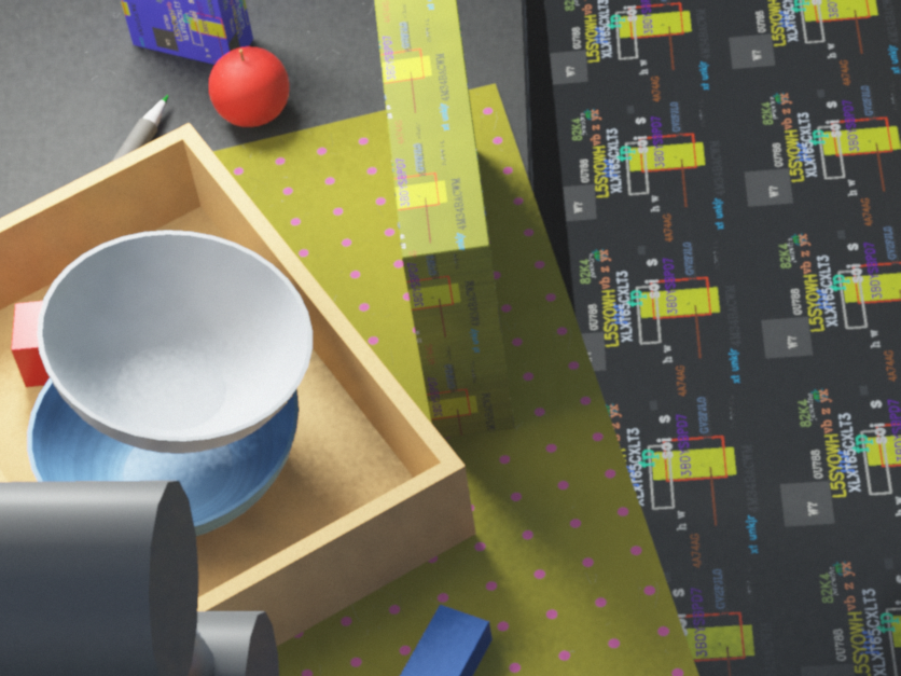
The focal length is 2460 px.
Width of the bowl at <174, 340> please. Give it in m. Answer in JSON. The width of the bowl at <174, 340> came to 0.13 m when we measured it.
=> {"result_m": 0.13}
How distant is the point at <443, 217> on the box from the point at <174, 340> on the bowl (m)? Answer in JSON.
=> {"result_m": 0.17}
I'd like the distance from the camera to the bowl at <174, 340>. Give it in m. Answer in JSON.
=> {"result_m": 1.23}
